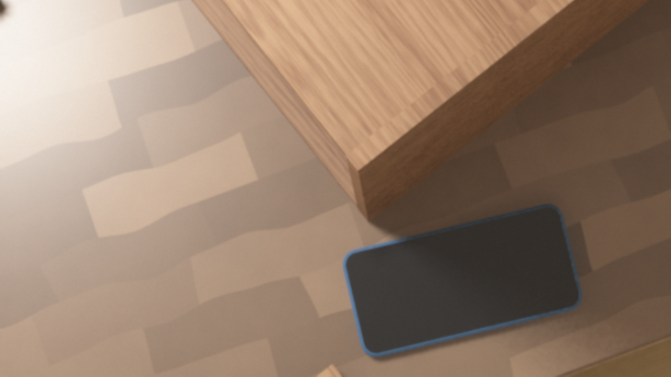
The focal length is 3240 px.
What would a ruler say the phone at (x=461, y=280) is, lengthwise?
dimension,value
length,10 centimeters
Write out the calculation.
Physical span ≈ 10.0 cm (given)
Answer: 10.0 cm
